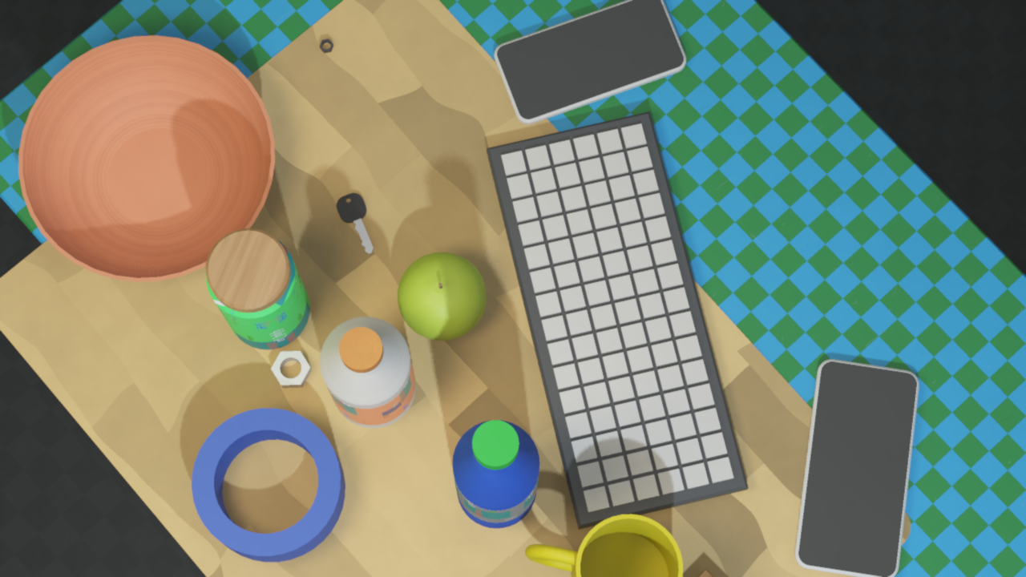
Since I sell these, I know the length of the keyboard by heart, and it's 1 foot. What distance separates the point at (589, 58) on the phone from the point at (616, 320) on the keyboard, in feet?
Approx. 0.7 feet.
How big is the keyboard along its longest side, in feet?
1 foot.
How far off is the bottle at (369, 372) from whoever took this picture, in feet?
Approx. 4.9 feet.
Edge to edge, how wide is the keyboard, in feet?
Approx. 0.4 feet.
